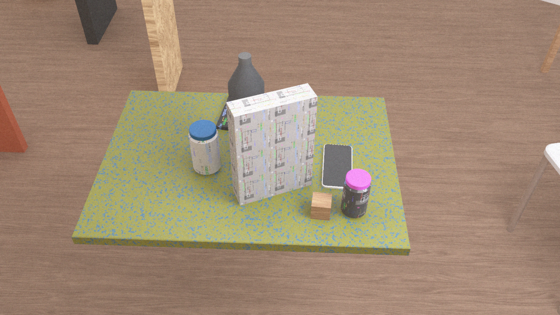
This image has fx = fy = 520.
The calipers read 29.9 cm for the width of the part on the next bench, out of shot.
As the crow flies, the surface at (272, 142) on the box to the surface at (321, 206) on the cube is 19.2 cm.
